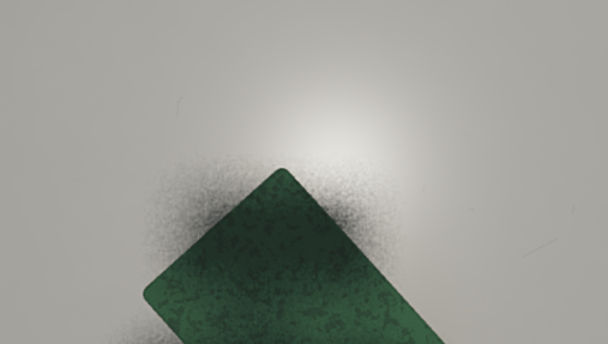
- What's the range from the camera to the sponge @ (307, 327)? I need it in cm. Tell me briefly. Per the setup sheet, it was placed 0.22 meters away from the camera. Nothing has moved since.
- The z-distance from the camera to the sponge @ (307, 327) is 22cm.
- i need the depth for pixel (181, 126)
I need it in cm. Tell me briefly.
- The range from the camera to pixel (181, 126) is 25.5cm.
